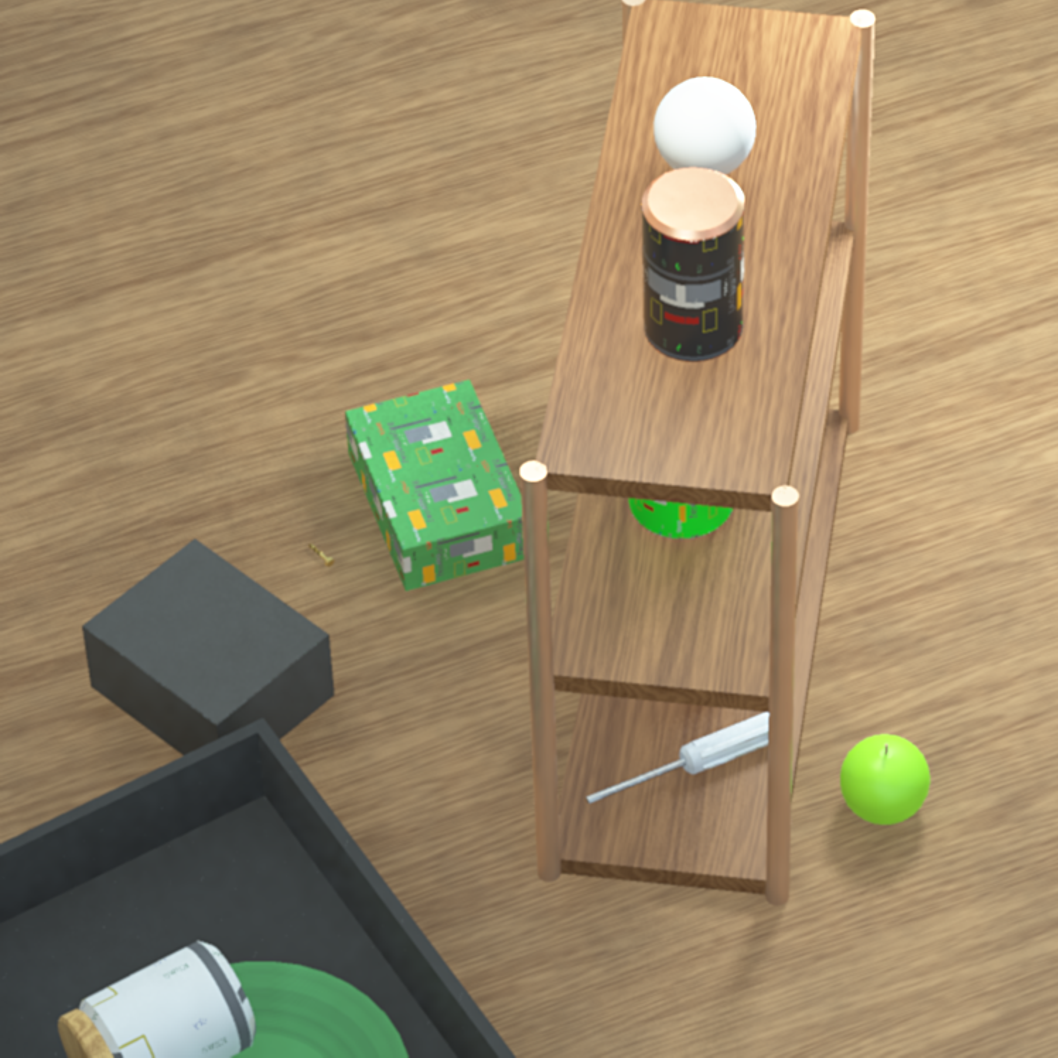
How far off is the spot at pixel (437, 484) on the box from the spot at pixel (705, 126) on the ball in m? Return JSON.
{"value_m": 0.48}
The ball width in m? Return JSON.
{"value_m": 0.07}
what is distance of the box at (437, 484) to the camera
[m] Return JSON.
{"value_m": 3.53}
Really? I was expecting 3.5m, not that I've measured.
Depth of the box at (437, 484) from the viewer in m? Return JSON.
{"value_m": 3.53}
